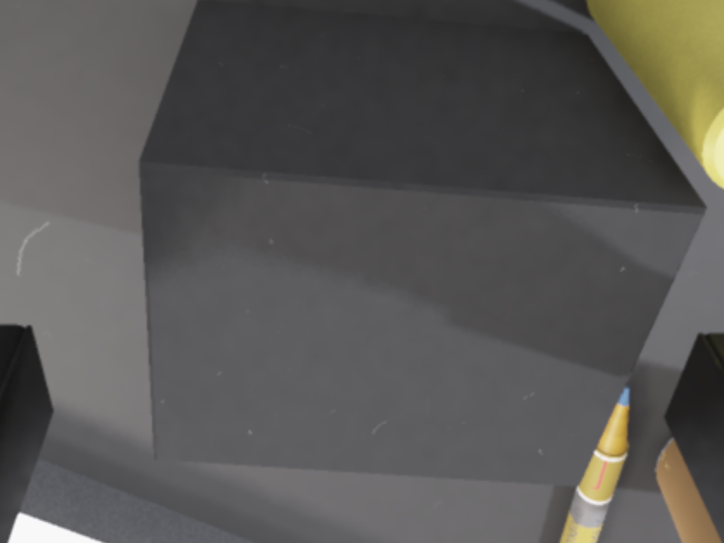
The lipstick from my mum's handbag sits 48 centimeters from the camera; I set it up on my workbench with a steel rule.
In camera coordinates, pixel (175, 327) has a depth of 13.5 centimeters.
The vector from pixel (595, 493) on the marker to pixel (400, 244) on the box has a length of 17.3 centimeters.
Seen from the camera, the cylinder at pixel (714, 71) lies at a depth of 12.3 centimeters.
